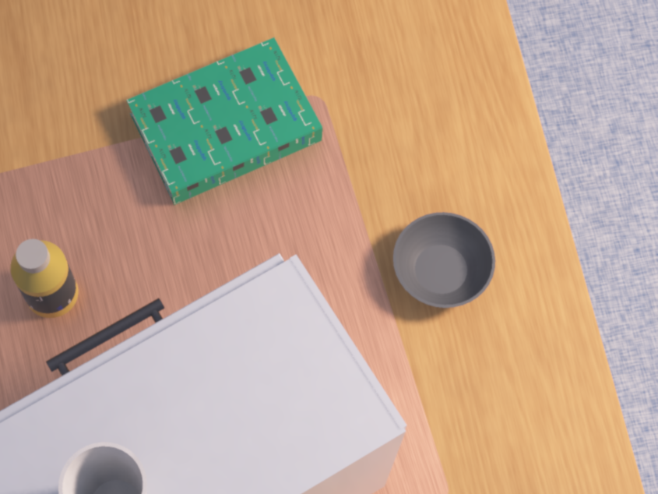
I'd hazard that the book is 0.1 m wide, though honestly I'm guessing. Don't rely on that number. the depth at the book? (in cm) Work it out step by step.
Physical span ≈ 12.4 cm
Edges: (203, 67), (249, 172)
Span in the image = √((249 - 203)² + (172 - 67)²) = 115 px
Focal length ≈ 1320 px
Depth = focal length · physical span / span in the image = 1320 · 12.4 / 115 = 142.3 cm
